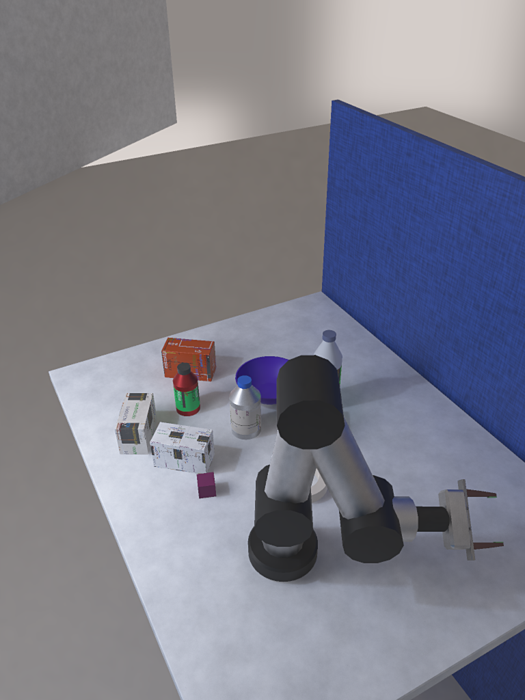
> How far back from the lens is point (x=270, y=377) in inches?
61.1 inches.
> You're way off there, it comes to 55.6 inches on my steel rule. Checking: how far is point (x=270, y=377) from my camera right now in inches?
55.6 inches.
